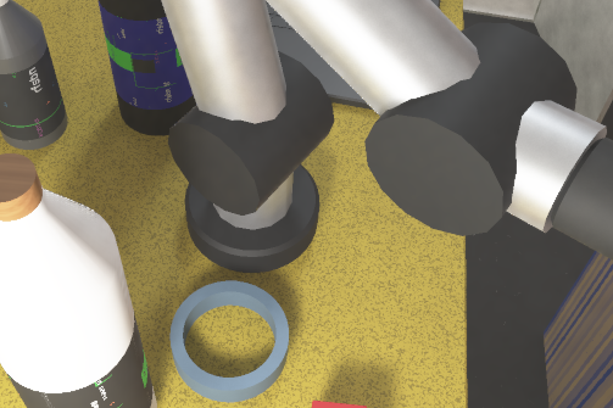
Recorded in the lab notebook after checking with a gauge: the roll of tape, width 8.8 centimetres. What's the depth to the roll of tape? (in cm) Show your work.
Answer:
True size = 8.8 cm (given)
Opposite edges: (171, 341), (288, 341)
Size in pixels = 288 - 171 = 117 px
Focal length ≈ 780 px
Distance = focal length × true size / size in pixels = 780 × 8.8 / 117 = 58.7 cm
